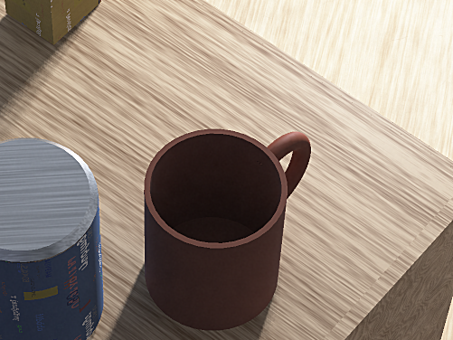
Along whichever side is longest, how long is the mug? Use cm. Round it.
Around 11cm

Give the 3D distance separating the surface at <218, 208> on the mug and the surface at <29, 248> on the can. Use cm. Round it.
Around 16cm

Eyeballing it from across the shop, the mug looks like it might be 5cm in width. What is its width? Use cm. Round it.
Around 7cm

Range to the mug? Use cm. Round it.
Around 99cm

